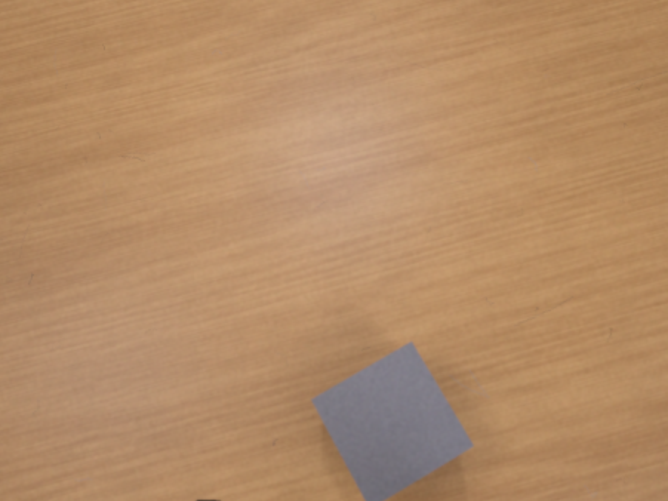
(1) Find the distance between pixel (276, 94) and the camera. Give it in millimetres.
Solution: Depth: 209 millimetres.
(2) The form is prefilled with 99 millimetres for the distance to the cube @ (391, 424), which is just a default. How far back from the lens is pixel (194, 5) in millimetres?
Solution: Maybe 221 millimetres.
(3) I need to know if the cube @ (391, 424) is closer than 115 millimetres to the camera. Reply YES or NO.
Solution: NO
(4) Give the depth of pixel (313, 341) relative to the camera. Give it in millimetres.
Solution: About 185 millimetres.
